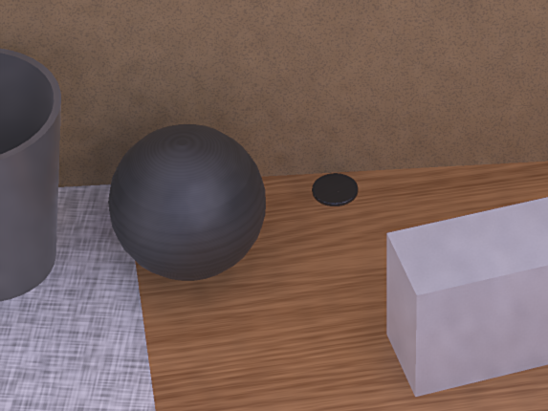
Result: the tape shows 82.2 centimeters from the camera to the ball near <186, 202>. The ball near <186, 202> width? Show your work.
Depth = 82.2 cm (from the question)
Edges: (108, 202), (265, 202)
Span in pixels = 265 - 108 = 157 px
Focal length ≈ 2050 px
Actual span = depth × span in pixels / focal length = 82.2 × 157 / 2050 = 6.3 cm
